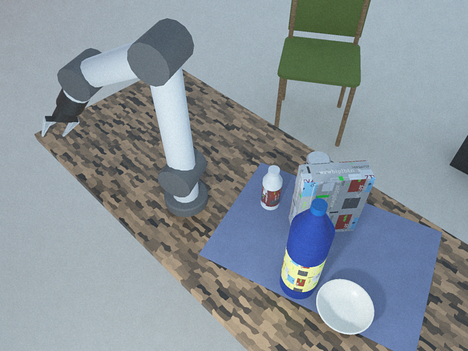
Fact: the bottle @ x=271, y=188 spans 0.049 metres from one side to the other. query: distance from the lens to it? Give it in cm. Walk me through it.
Real size: about 4.9 cm (given)
Endpoints: (262, 186), (281, 188)
Size in pixels = sqrt((281 - 262)^2 + (188 - 186)^2) = 19 px
Focal length: about 390 px
Depth = focal length * real size / size in pixels = 390 * 4.9 / 19 = 100.6 cm
